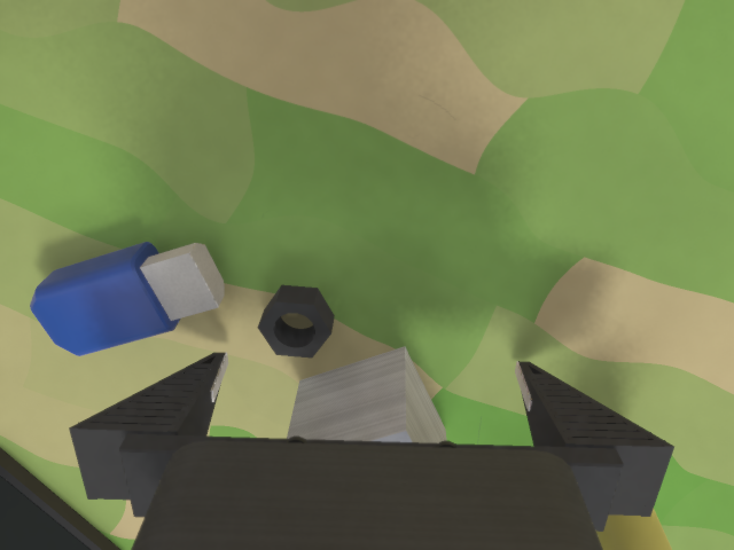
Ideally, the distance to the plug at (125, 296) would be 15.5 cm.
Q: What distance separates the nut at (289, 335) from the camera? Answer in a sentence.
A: It's 18.6 cm away.
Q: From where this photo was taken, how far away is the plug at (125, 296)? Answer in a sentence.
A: Its depth is about 16.7 cm.
